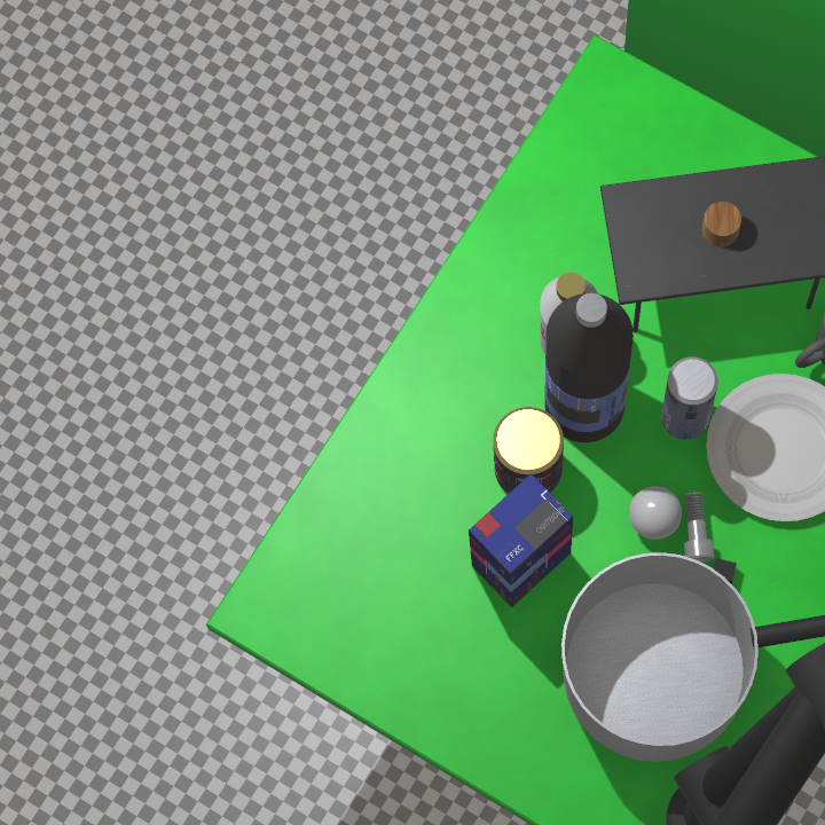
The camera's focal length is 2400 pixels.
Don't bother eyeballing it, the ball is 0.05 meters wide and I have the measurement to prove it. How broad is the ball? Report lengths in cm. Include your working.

Physical size = 5.0 cm (your figure)
So the width is 5.0 cm.
